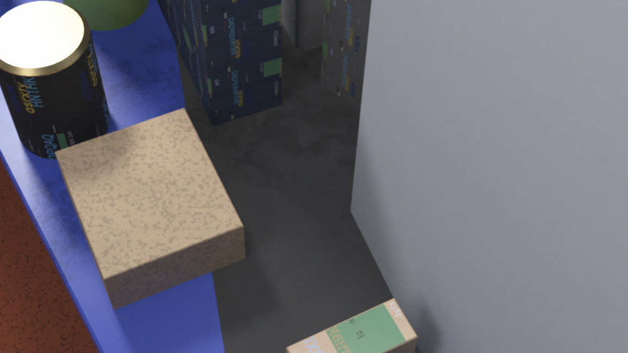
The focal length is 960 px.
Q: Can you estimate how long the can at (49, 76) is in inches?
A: 4.5 inches
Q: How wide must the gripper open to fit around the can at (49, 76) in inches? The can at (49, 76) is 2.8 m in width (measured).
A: About 2.8 inches, going by the photo. Is 2.8 m a typo?
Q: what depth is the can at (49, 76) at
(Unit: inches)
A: 27 inches
